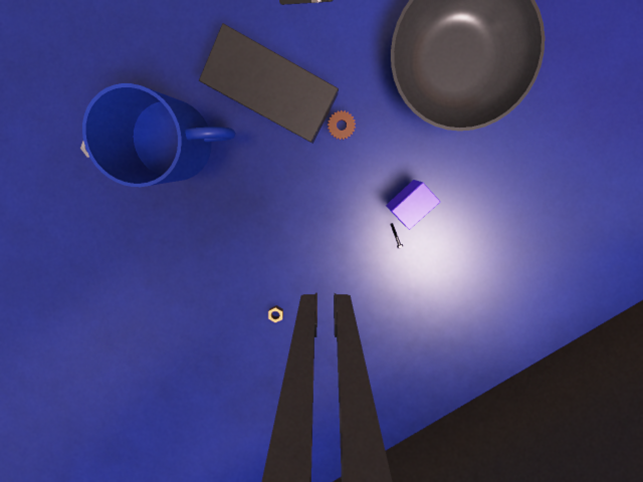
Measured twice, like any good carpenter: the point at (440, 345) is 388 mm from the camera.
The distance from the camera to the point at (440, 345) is 388 mm.
